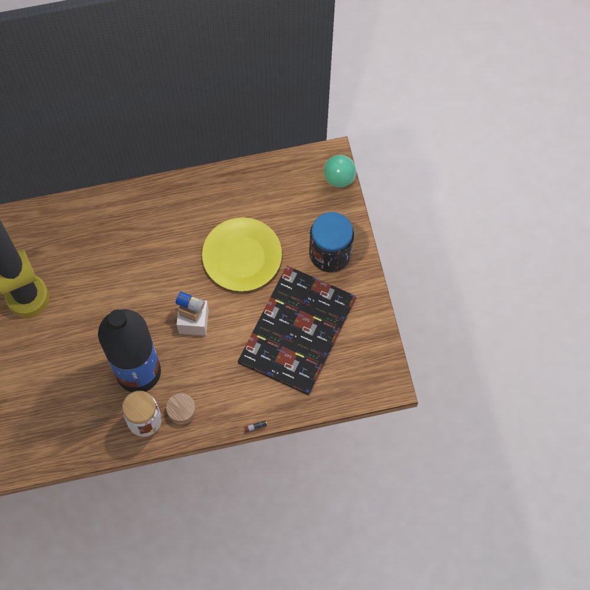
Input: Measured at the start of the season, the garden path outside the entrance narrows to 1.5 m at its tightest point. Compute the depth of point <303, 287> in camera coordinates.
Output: Approximately 2.41 m.
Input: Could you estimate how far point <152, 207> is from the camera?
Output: The camera is 2.48 m from point <152, 207>.
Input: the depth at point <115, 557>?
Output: It's 3.05 m away.
